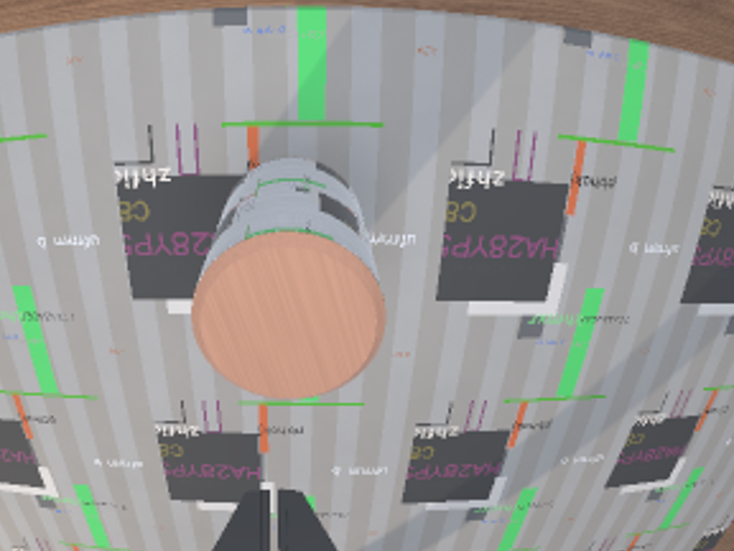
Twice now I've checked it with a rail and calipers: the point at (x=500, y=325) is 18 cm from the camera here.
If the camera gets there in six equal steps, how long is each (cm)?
Going by the figure you gave, it's 3 cm.
